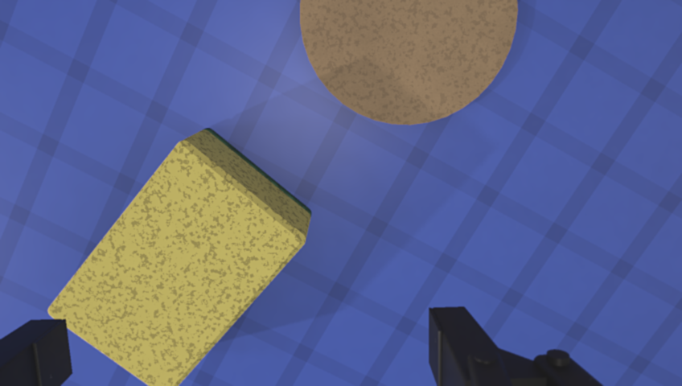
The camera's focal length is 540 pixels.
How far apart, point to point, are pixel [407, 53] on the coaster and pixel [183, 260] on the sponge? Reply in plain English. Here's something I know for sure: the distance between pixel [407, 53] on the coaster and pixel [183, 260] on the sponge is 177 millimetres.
In the real scene, pixel [407, 53] on the coaster and pixel [183, 260] on the sponge are separated by 177 millimetres, point to point.
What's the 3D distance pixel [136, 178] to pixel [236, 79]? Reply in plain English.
The segment joining pixel [136, 178] and pixel [236, 79] has a length of 92 millimetres.
